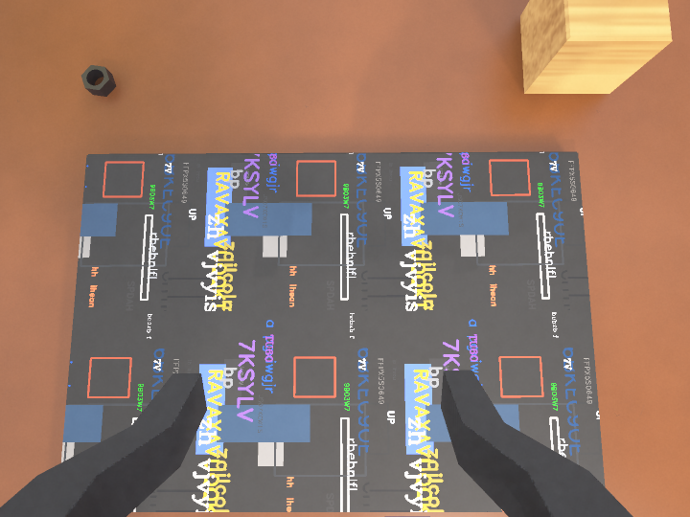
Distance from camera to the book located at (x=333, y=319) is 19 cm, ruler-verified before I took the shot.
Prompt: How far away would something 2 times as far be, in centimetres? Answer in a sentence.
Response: It works out to 38 cm.

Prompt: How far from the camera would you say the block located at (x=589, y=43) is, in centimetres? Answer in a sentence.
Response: The camera is 17.3 cm from the block located at (x=589, y=43).

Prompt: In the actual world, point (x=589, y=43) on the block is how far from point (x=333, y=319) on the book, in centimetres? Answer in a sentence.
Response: It comes to 16.2 cm.

